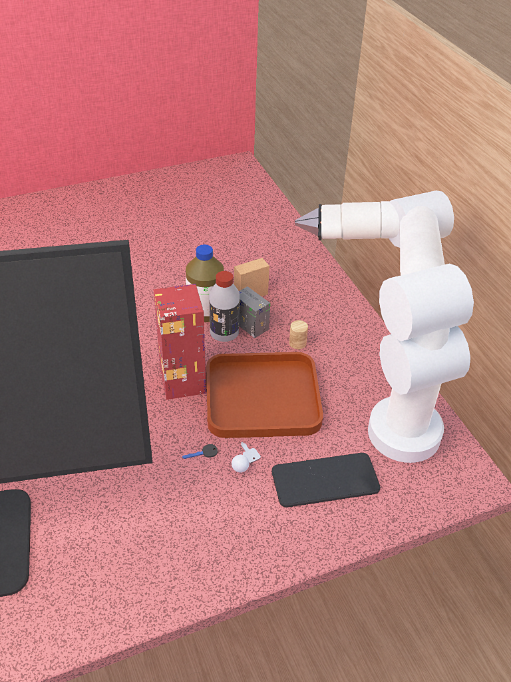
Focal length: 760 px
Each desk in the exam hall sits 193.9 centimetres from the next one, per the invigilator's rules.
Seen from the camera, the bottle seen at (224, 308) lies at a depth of 133.9 centimetres.
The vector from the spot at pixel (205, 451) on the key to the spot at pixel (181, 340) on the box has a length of 18 centimetres.
